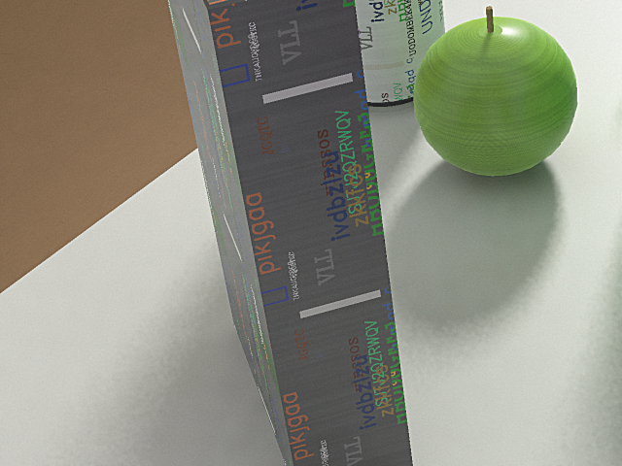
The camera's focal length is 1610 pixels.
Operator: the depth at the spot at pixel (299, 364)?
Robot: 47.3 centimeters
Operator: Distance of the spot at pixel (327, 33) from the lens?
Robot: 41.2 centimeters
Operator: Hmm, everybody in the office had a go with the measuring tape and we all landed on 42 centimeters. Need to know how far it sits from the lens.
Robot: 42 centimeters
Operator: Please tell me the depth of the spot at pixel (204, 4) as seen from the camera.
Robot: 41 centimeters
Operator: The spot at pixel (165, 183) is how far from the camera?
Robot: 67.4 centimeters
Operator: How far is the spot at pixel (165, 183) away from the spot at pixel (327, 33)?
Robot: 26.4 centimeters
